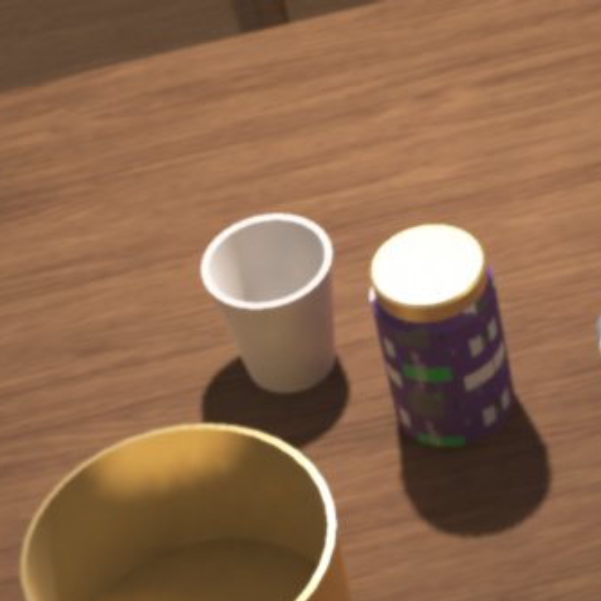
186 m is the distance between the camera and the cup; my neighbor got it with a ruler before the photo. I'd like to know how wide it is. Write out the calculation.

186 m can't be right, so I'll go by the picture.
Depth ≈ 186.2 cm
Opposite edges: (217, 306), (332, 301)
Size in the image = √((332 − 217)² + (306 − 301)²) = 115 px
Focal length ≈ 3220 px
Actual size = depth × size in the image ÷ focal length = 186.2 × 115 ÷ 3220 = 6.7 cm
